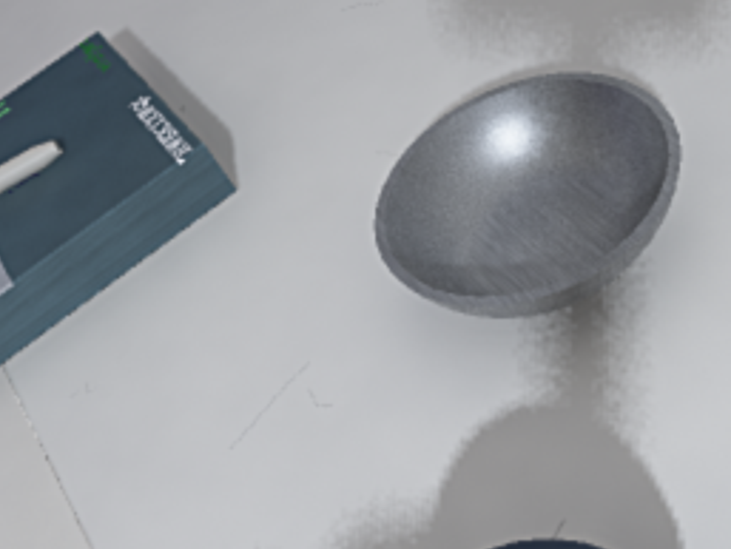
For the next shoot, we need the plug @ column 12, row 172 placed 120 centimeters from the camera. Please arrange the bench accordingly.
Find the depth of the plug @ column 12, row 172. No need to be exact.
Around 37 centimeters
